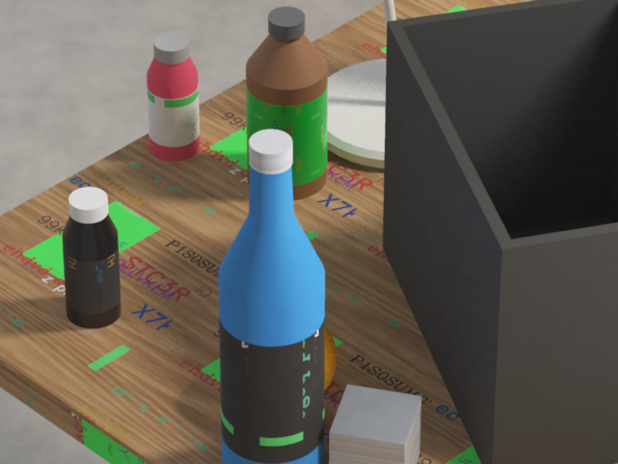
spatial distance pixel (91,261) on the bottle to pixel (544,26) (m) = 0.4
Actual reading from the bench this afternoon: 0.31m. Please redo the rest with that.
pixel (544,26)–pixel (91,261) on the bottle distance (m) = 0.31
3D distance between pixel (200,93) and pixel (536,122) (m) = 1.22
